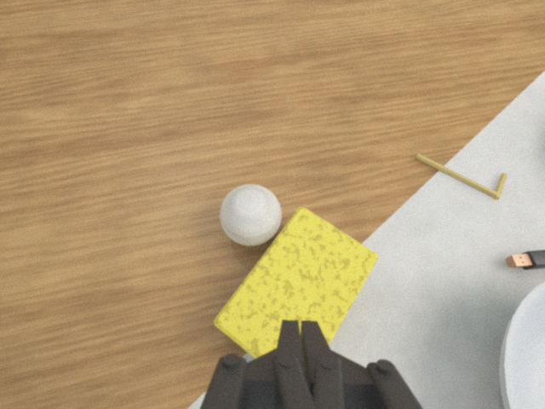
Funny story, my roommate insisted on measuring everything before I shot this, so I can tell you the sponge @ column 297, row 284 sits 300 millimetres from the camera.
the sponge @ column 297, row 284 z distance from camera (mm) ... 300
